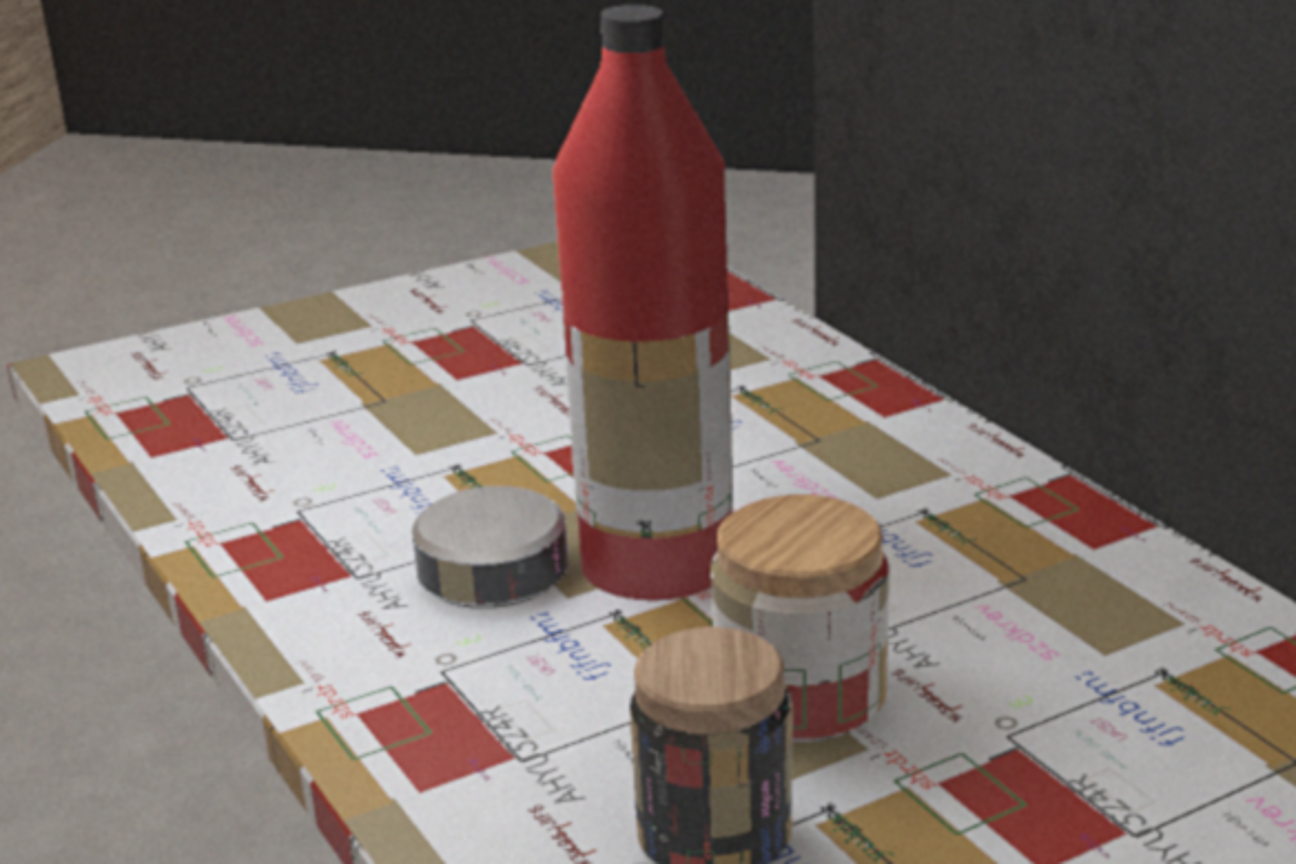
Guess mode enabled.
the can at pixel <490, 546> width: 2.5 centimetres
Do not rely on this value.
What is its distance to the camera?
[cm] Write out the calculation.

Actual size: about 8.1 cm
Endpoints: (416, 554), (566, 539)
Size in the image = sqrt((566 - 416)^2 + (554 - 539)^2) = 151 px
Focal length: about 1940 px
Distance from the camera = focal length * actual size / size in the image = 1940 * 8.1 / 151 = 104.1 cm
